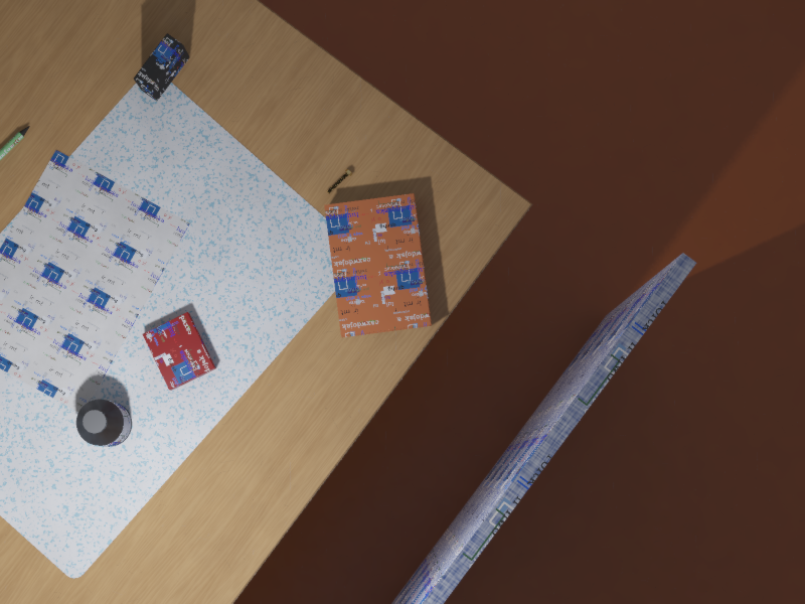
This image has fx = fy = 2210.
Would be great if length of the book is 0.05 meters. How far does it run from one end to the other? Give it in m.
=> roughly 0.18 meters
